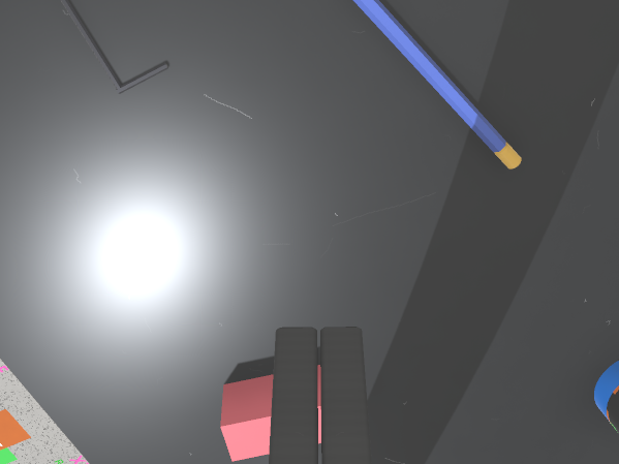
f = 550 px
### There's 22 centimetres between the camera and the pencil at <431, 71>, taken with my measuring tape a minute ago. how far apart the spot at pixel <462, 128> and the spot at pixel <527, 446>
About 20.1 centimetres.

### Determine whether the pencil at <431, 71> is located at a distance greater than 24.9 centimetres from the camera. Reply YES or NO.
NO.

